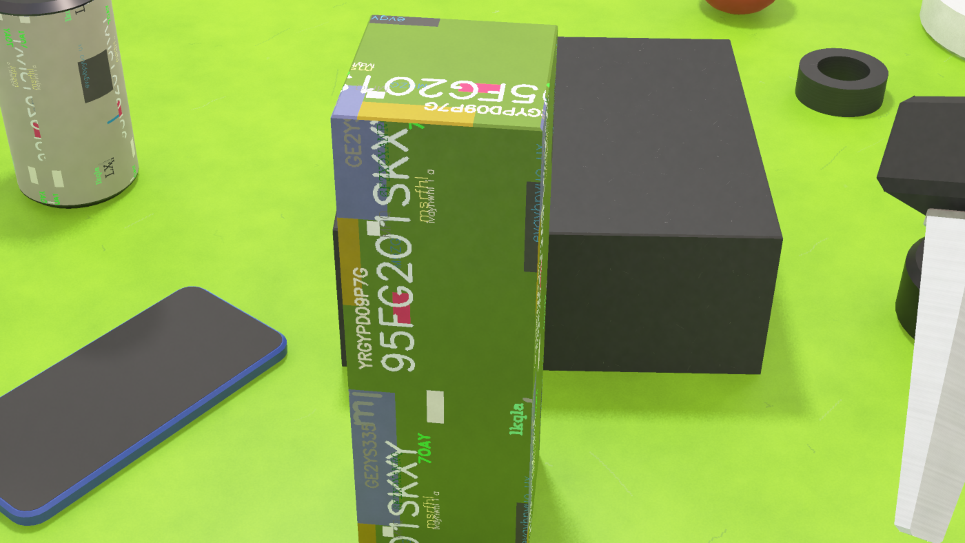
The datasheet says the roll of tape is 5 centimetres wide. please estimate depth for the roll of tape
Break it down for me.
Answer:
Physical span = 5.0 cm (from the question)
Opposite edges: (798, 75), (885, 89)
Span in pixels = sqrt((885 - 798)^2 + (89 - 75)^2) = 88 px
Focal length ≈ 1390 px
Distance from the camera = focal length * physical span / span in pixels = 1390 * 5.0 / 88 = 79.0 cm
